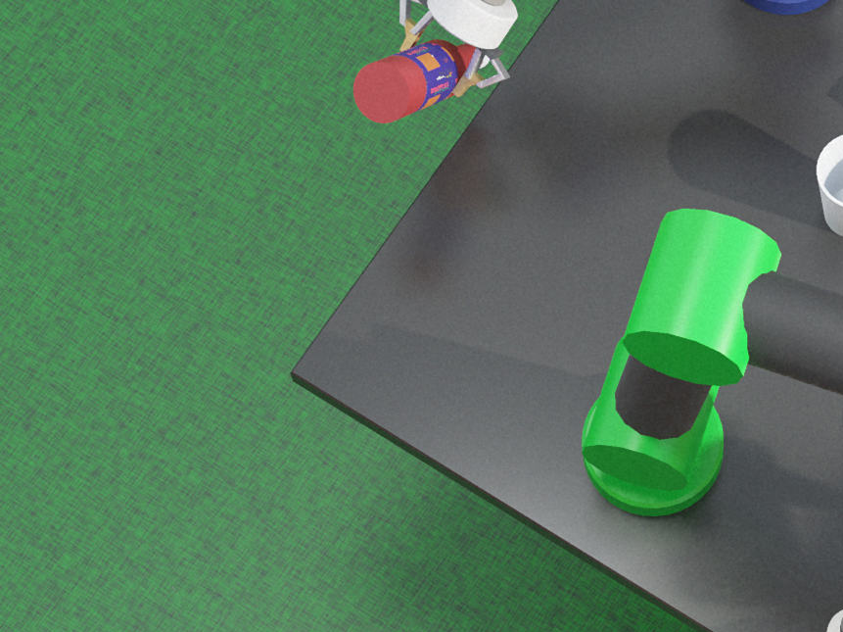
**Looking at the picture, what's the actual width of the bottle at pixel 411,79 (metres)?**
0.06

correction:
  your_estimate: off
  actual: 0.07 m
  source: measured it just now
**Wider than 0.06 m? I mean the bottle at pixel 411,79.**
Yes

